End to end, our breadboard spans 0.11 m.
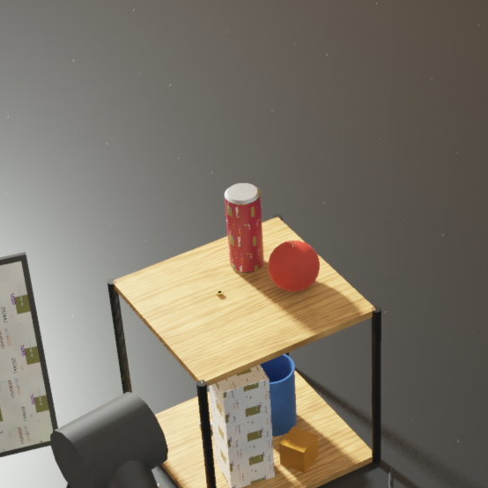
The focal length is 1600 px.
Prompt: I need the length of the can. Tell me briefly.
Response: close to 0.14 m

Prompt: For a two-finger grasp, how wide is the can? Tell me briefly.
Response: 0.05 m wide.

